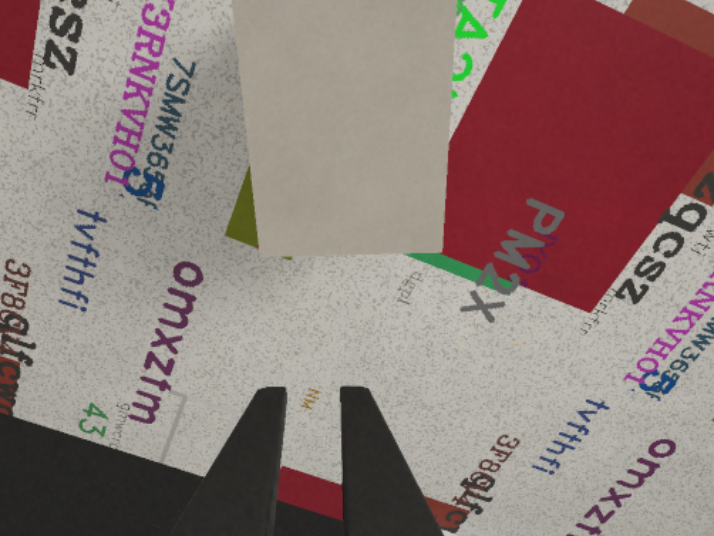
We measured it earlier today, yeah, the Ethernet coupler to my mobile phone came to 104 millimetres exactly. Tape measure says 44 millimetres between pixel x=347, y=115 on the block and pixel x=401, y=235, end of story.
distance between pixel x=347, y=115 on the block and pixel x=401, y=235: 44 millimetres.
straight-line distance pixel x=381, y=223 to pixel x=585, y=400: 225 millimetres.
